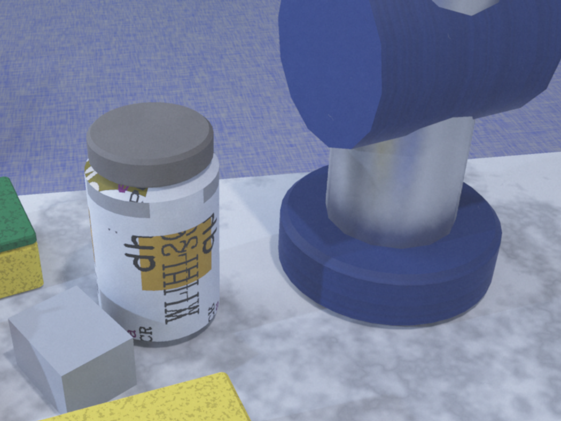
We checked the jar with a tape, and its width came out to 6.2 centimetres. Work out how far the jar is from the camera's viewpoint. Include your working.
Real size ≈ 6.2 cm (your figure)
Edges: (90, 222), (219, 221)
Size in pixels = √((219 - 90)² + (222 - 221)²) = 129 px
Focal length ≈ 810 px
Distance from the camera = focal length · real size / size in pixels = 810 · 6.2 / 129 = 38.9 cm
